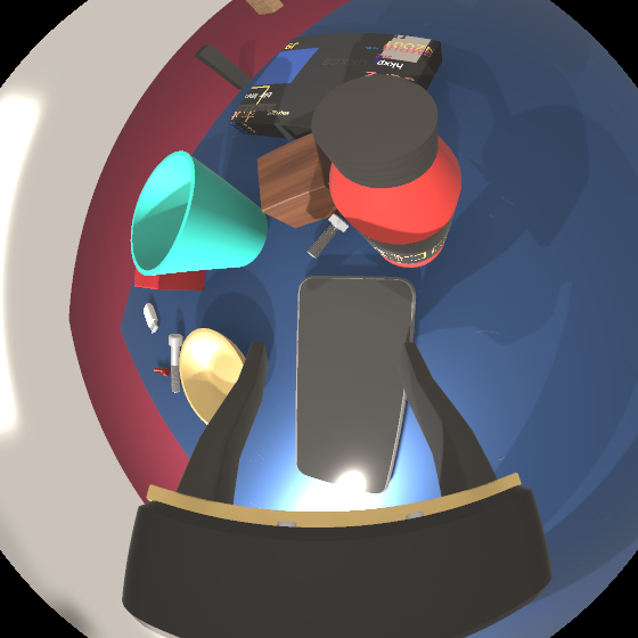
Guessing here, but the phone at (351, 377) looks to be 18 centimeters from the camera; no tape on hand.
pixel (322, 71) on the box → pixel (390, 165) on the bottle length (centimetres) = 18
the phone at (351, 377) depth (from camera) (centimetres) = 15
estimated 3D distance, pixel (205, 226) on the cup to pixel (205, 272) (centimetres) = 10
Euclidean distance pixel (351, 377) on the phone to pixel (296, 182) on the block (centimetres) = 12
